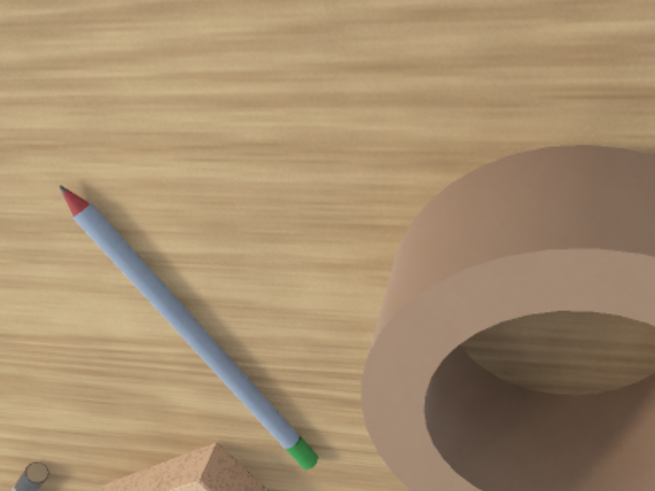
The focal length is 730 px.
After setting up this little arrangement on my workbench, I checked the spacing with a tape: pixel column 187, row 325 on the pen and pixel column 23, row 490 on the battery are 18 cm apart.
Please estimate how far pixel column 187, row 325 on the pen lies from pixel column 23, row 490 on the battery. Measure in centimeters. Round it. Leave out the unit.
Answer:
18
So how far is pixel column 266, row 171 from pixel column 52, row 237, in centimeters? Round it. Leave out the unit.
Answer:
11
